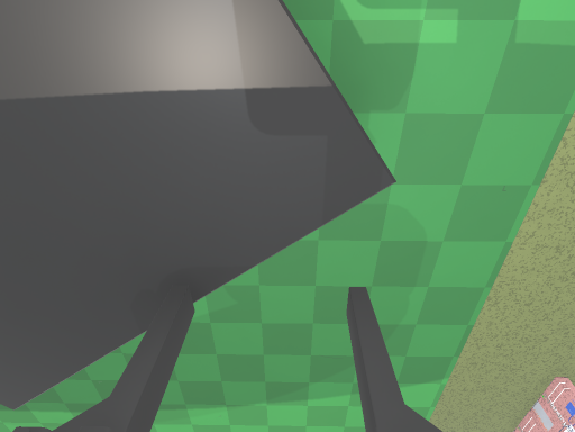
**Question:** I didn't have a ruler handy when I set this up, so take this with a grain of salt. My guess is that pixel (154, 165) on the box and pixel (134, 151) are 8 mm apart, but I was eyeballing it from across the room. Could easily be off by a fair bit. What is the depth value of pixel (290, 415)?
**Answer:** Approximately 277 mm.

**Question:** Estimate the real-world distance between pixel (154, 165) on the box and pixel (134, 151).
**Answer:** Approximately 6 mm.

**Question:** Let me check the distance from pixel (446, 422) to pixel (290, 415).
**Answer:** About 1771 mm.

